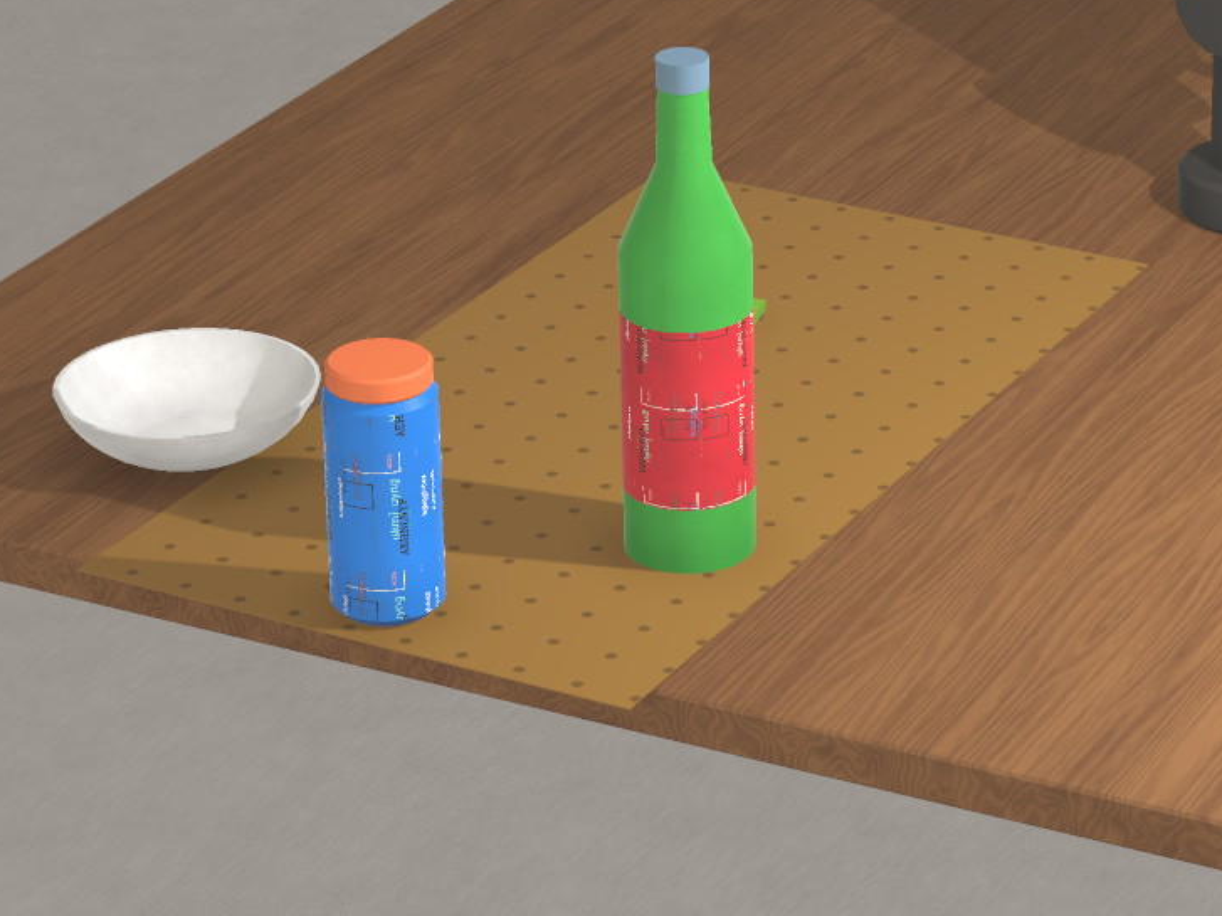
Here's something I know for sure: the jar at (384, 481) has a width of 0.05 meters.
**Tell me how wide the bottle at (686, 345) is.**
0.06 meters.

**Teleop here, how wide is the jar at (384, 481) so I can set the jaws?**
0.05 meters.

